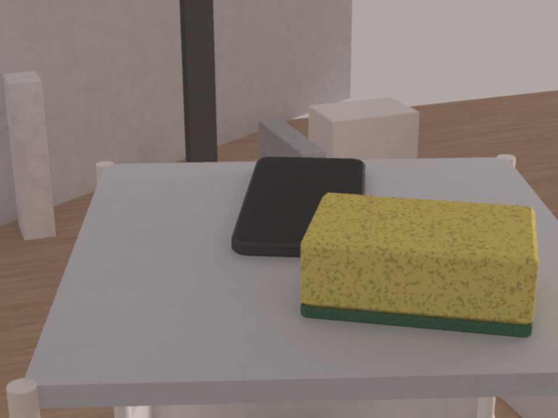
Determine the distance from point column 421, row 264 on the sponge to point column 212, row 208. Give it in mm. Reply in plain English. They're about 187 mm apart.
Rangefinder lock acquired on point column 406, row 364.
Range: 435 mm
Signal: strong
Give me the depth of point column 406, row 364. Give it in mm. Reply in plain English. No need to estimate: it's 435 mm.
